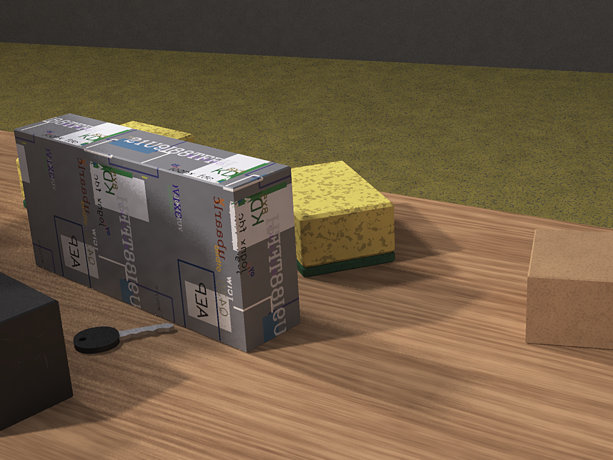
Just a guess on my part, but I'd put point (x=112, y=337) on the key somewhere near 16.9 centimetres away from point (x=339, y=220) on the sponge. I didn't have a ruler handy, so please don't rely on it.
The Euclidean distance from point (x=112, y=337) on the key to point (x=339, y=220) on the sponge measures 15 centimetres.
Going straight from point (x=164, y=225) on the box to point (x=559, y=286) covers 20.5 centimetres.
